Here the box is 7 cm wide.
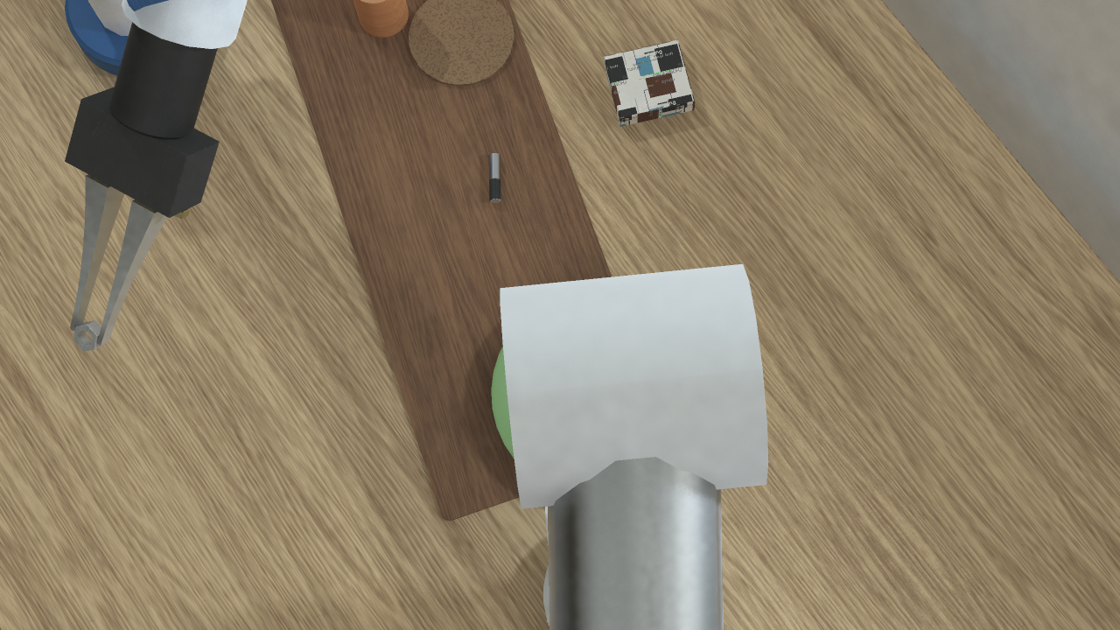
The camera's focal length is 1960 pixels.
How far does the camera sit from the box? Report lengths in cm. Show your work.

True span ≈ 7.0 cm, as given
Edge pixels: (611, 91), (687, 74)
Span in the image = sqrt((687 - 611)^2 + (91 - 74)^2) = 78 px
Depth = focal length * true span / span in the image = 1960 * 7.0 / 78 = 175.9 cm
